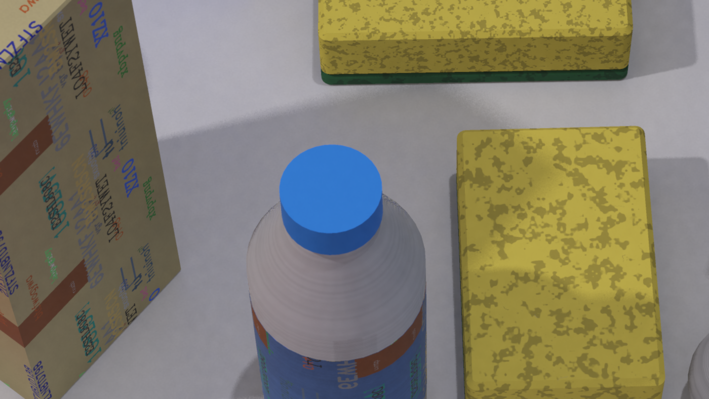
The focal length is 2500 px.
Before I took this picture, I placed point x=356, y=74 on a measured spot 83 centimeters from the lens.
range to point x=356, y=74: 83 centimeters.
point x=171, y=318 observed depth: 79 centimeters.
